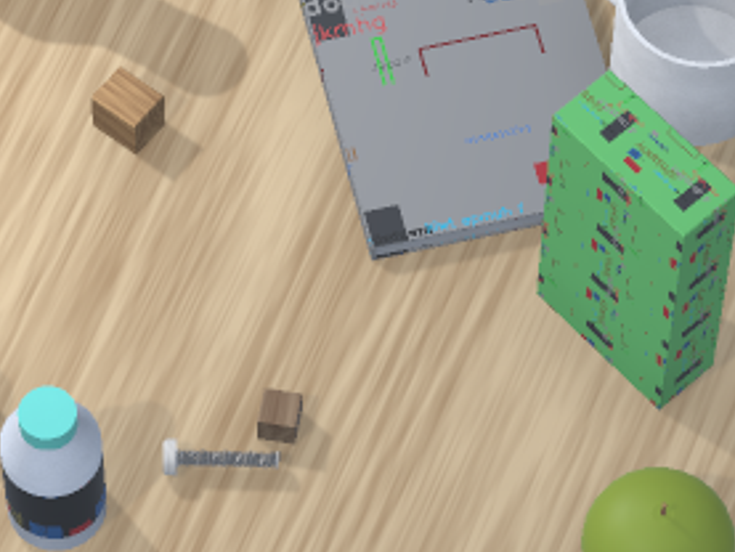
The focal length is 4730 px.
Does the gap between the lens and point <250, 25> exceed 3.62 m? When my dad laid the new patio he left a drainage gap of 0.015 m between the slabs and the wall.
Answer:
nope
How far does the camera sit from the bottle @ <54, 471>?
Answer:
2.4 m
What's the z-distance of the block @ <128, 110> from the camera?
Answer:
2.57 m
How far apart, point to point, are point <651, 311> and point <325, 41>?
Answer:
0.28 m
